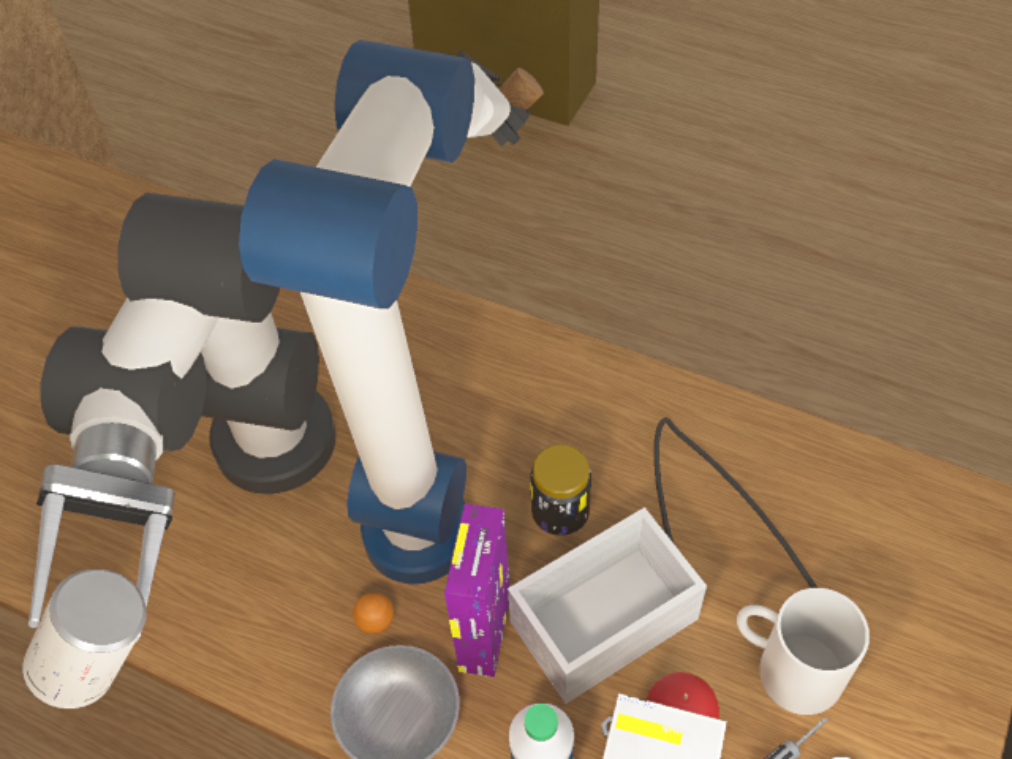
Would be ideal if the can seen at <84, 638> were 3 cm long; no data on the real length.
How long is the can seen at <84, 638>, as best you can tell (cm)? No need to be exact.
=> 12
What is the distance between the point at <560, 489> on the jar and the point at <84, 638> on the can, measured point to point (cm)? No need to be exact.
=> 49
